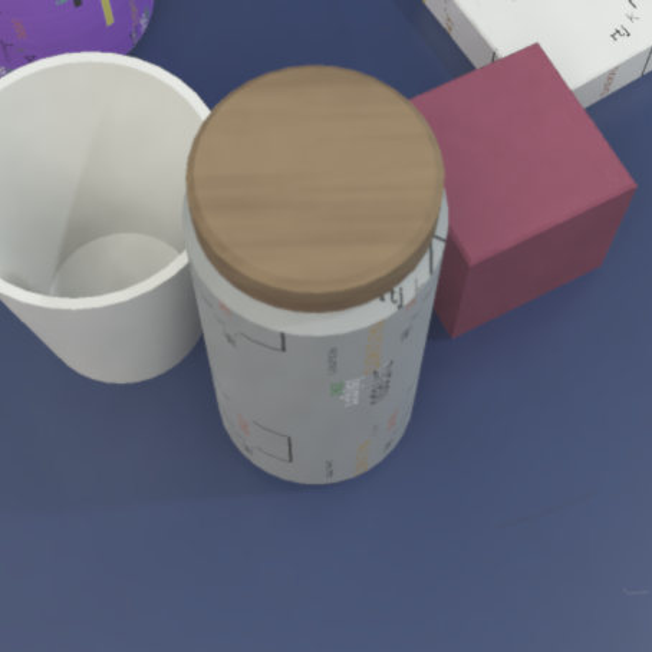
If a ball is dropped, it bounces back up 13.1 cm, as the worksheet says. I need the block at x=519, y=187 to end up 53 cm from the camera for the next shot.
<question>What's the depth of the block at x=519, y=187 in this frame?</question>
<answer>39.1 cm</answer>
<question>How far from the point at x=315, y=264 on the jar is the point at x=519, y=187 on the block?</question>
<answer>12.6 cm</answer>
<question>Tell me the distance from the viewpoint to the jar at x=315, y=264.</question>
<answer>28.3 cm</answer>
